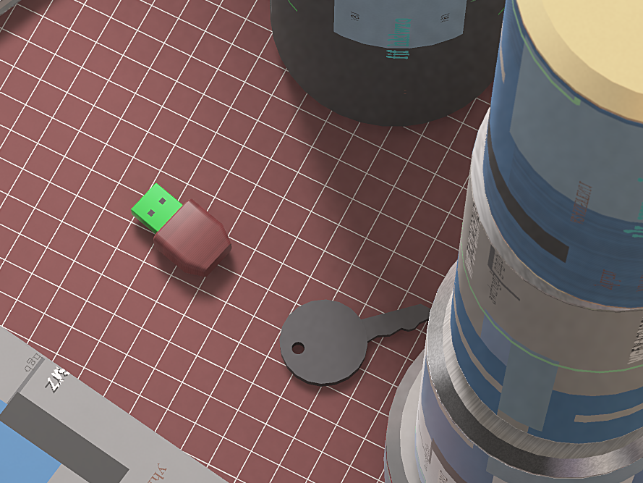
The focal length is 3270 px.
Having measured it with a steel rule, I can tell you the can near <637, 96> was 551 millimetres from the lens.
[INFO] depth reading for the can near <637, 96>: 551 millimetres
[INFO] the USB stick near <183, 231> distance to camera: 894 millimetres
